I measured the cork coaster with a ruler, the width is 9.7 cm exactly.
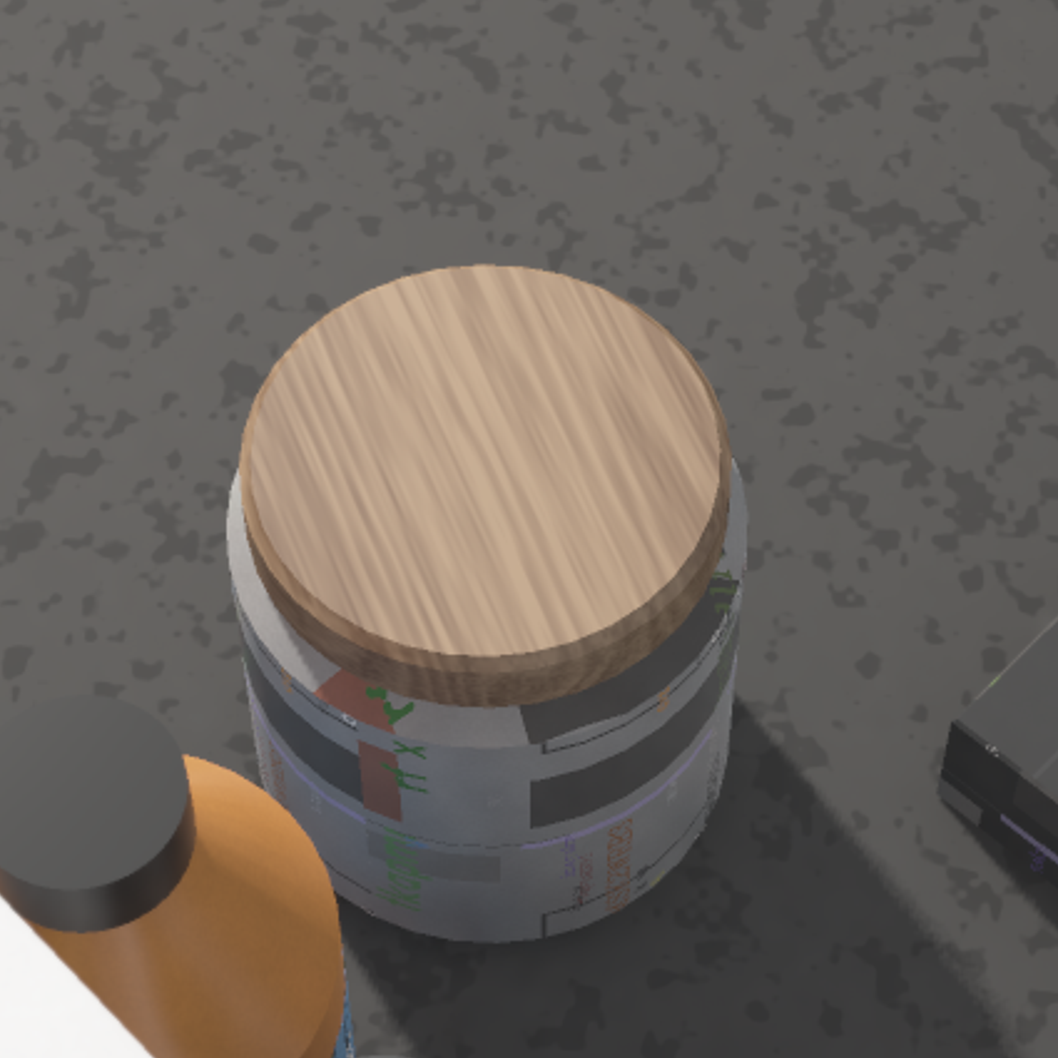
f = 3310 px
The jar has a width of 8.5 cm.
